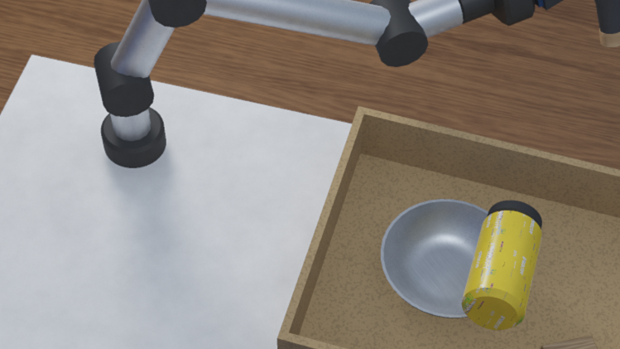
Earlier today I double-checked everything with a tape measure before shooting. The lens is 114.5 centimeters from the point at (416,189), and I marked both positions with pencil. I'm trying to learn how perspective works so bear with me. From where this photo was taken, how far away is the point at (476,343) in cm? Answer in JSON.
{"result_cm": 104.5}

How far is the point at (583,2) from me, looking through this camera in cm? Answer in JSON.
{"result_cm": 232.5}

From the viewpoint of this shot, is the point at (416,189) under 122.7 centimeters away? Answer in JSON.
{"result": true}

